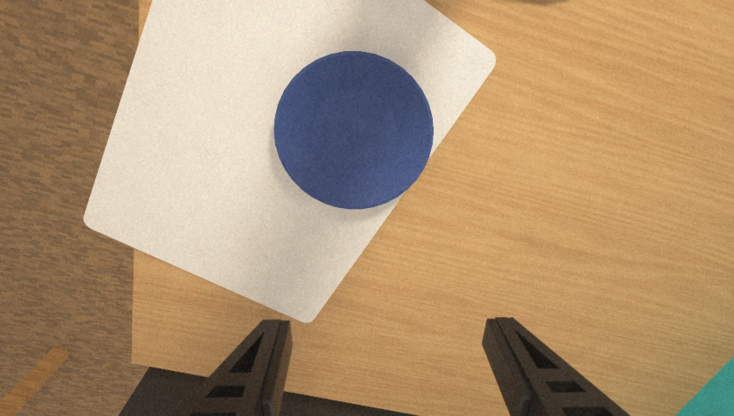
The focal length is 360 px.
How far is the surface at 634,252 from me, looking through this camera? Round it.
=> About 44 cm from the camera.
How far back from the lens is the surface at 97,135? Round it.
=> 123 cm.
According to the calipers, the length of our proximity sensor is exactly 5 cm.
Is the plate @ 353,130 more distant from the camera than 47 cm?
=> No
